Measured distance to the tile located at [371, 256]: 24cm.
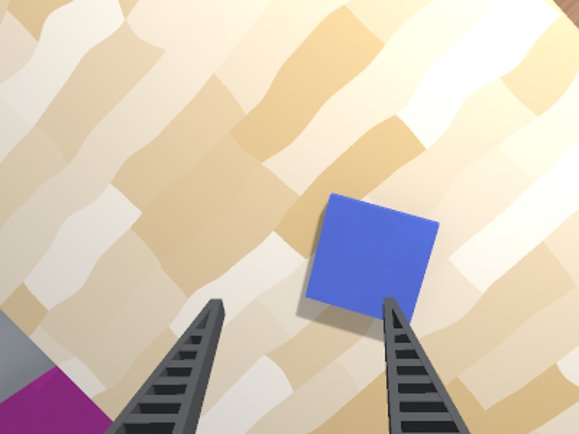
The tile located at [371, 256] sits 24cm from the camera.
